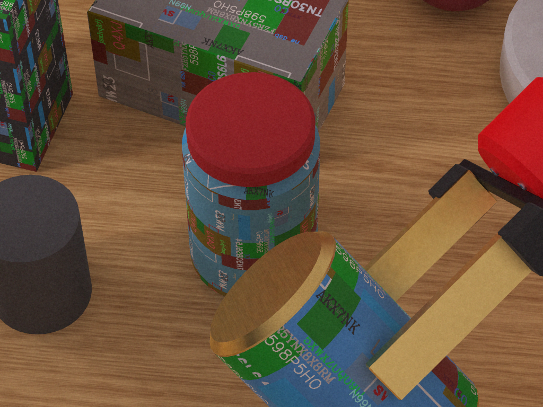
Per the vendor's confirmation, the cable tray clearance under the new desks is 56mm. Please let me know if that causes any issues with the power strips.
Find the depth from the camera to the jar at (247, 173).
820mm.

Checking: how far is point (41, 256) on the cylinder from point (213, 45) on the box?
161mm.

